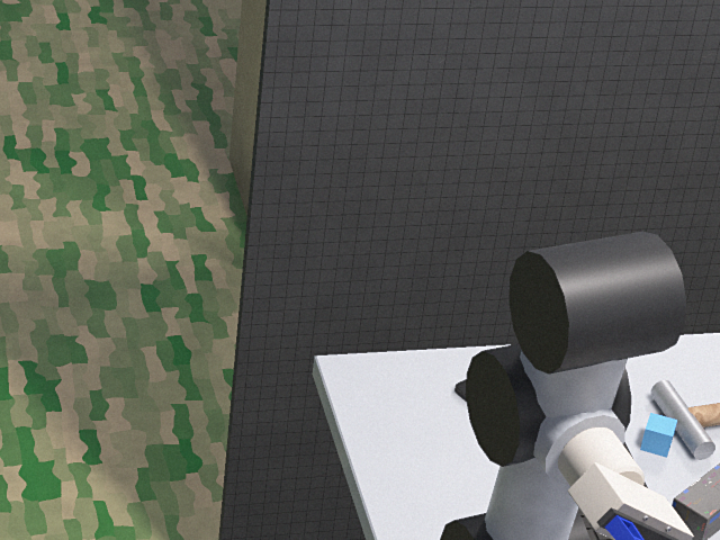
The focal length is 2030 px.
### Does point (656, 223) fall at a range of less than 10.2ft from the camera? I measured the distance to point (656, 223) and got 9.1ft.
yes

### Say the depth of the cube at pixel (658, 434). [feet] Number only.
7.3

